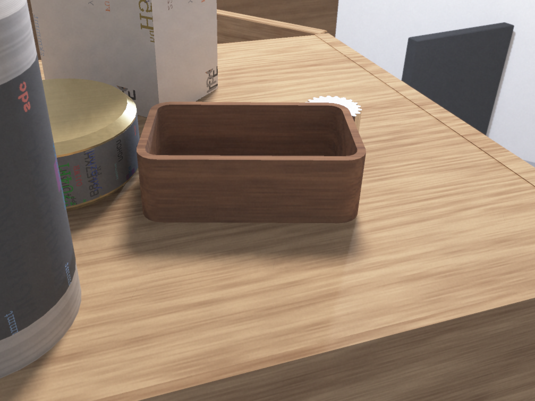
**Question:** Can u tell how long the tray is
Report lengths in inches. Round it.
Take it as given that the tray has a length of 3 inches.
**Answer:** 3 inches.

